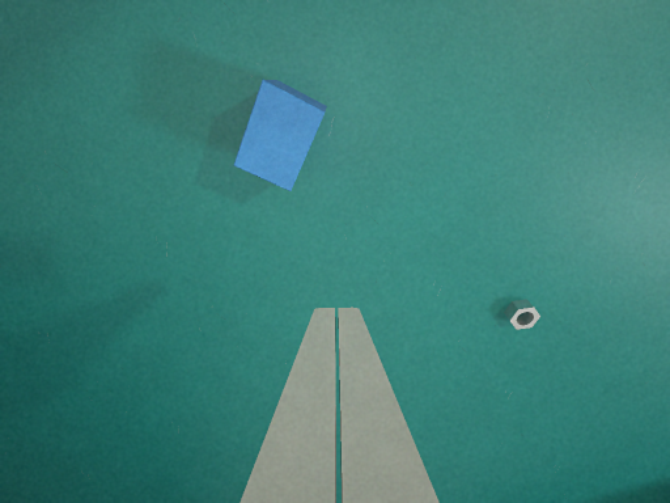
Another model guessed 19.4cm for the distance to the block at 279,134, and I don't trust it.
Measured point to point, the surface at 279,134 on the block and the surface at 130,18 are 13.7cm apart.
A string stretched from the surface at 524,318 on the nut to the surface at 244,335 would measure 29.2cm.
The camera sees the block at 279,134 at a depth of 19.9cm.
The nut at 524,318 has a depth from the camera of 33.2cm.
